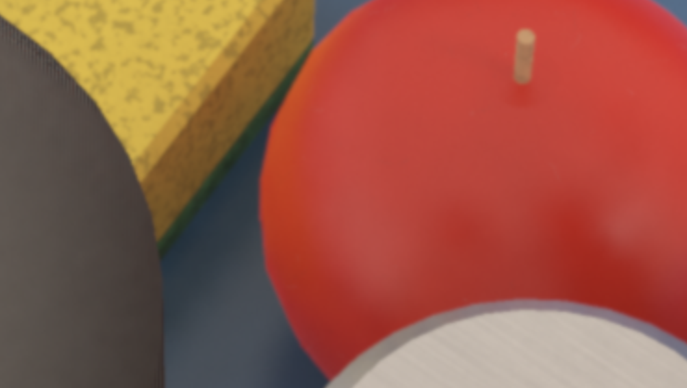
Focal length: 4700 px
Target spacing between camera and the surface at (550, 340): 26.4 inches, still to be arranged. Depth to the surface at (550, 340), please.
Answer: 23.5 inches.
